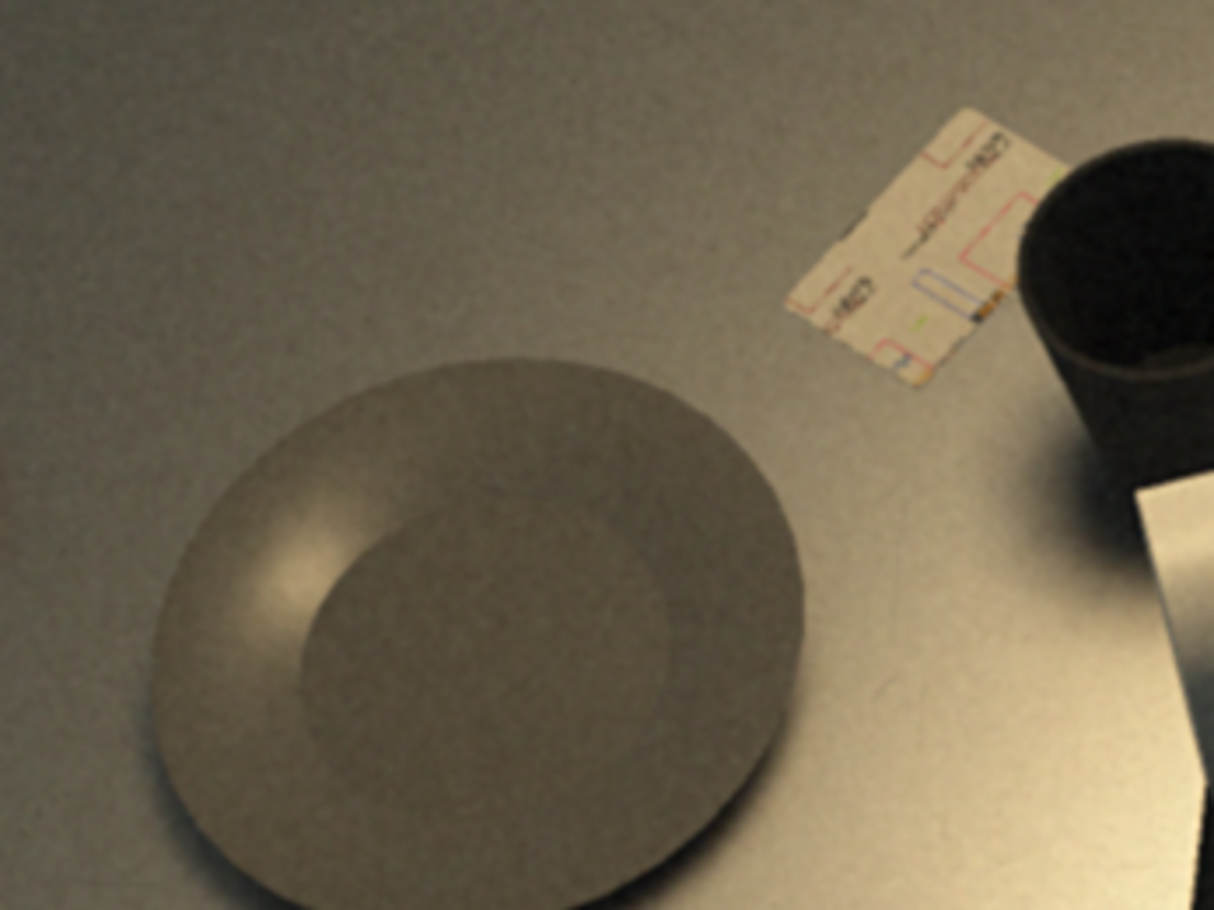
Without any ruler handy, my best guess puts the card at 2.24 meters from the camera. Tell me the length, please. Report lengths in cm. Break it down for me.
Distance ≈ 171.5 cm
Opposite edges: (851, 345), (1031, 149)
Size in the image = √((1031 − 851)² + (345 − 149)²) = 266 px
Focal length ≈ 5790 px
Physical size = distance × size in the image ÷ focal length = 171.5 × 266 ÷ 5790 = 7.9 cm
